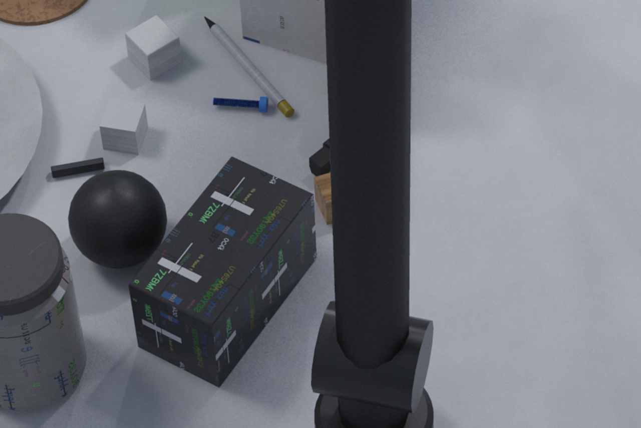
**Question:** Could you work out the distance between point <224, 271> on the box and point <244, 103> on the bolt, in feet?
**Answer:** 0.7 feet

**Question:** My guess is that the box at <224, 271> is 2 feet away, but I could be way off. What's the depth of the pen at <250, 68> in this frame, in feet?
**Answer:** 5.5 feet

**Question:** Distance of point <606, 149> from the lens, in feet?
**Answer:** 5.4 feet

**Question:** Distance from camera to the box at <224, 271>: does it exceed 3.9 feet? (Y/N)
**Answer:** Y

